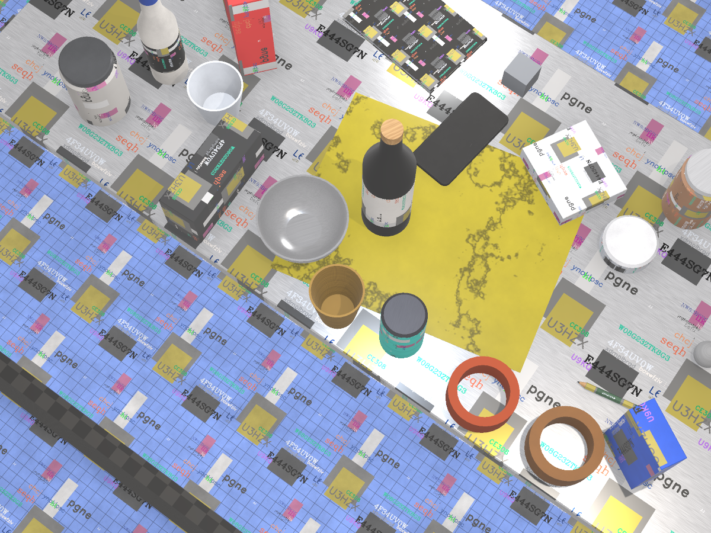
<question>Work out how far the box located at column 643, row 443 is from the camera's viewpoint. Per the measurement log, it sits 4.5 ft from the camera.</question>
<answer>4.5 ft.</answer>
